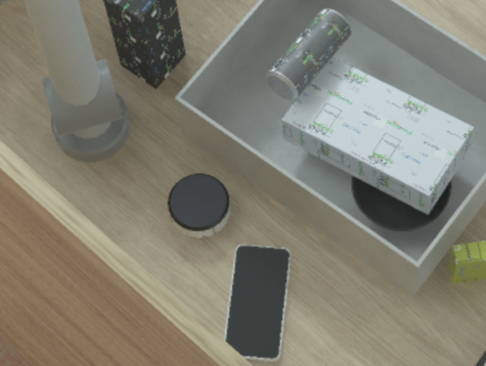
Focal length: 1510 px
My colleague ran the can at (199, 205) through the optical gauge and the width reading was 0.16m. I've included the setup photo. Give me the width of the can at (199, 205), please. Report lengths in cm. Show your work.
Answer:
True size = 16.0 cm (your figure)
So the width is 16.0 cm.
